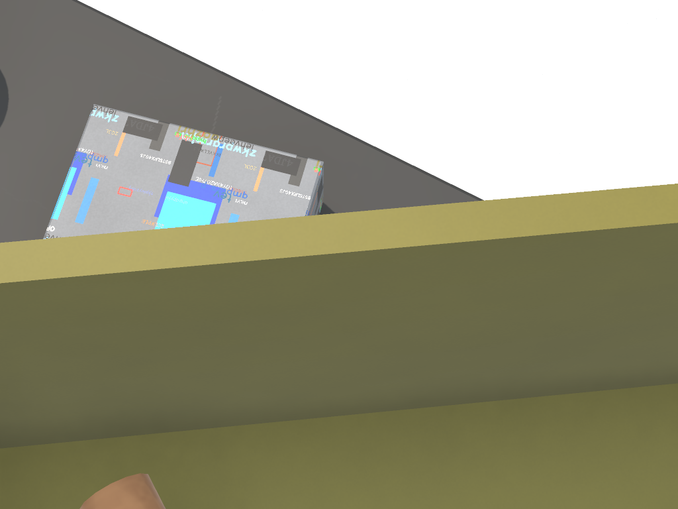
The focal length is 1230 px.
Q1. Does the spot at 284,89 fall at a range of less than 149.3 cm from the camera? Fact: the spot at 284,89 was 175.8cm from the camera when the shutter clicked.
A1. No

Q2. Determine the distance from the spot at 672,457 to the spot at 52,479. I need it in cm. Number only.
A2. 27

